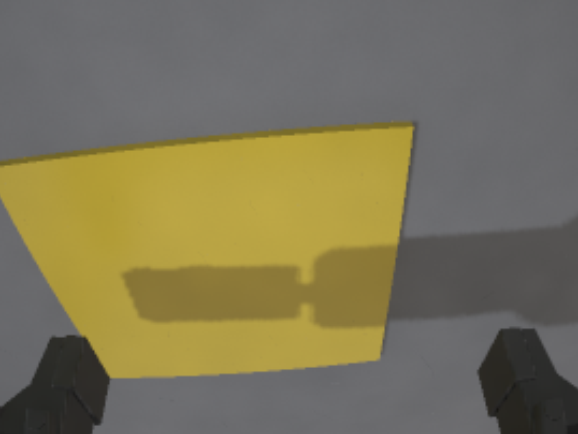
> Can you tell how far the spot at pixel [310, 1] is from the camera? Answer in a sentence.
The distance between the lens and the spot at pixel [310, 1] is 8.7 cm.
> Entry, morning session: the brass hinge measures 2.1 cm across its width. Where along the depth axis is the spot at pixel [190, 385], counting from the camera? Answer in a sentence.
Along the camera's viewing axis, the spot at pixel [190, 385] is 18.4 cm out.
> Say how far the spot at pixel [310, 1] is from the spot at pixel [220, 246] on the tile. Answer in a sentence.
The segment joining the spot at pixel [220, 246] on the tile and the spot at pixel [310, 1] has a length of 6.6 cm.
